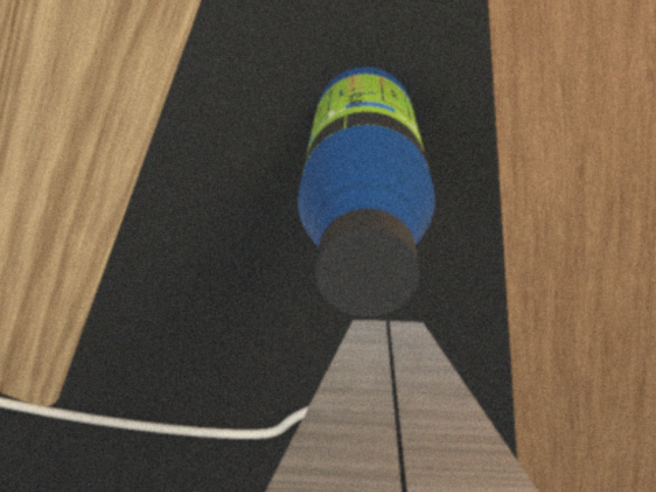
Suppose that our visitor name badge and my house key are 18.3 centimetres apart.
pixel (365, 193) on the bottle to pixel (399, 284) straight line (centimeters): 3.1
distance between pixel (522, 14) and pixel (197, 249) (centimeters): 92.5
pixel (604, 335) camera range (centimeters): 139.3
